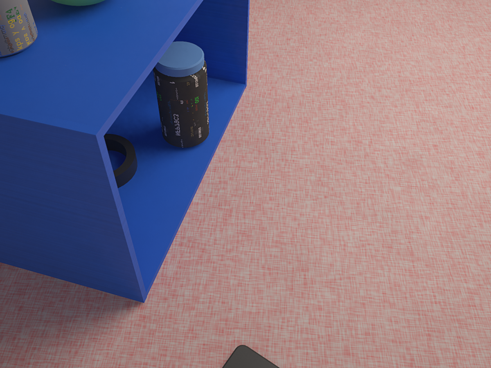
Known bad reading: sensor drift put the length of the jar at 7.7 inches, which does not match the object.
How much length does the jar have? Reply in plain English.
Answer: The true length of the jar, not its pixel size, is 6.3 inches.
